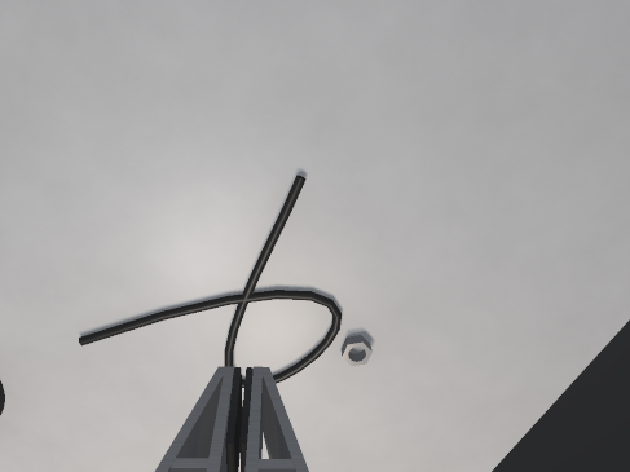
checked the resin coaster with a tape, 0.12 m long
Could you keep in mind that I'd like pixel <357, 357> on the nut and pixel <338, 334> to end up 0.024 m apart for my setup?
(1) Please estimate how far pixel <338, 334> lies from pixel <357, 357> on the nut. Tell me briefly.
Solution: ~0.023 m
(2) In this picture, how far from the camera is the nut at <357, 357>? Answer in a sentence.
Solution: The camera is 0.402 m from the nut at <357, 357>.
